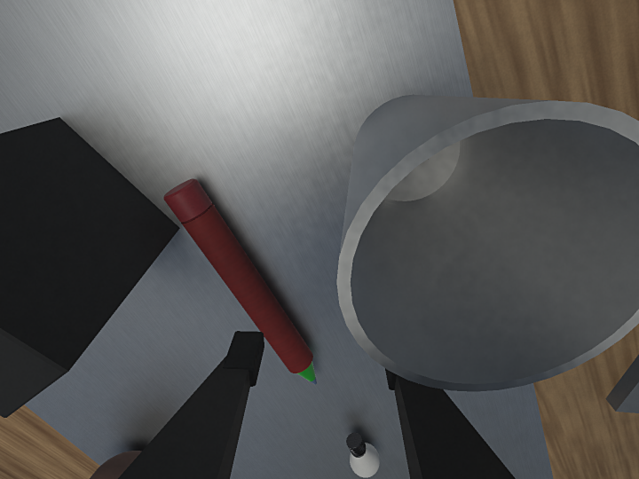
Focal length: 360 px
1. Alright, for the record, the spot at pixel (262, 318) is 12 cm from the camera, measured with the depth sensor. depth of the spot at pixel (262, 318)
Depth: 12 cm.
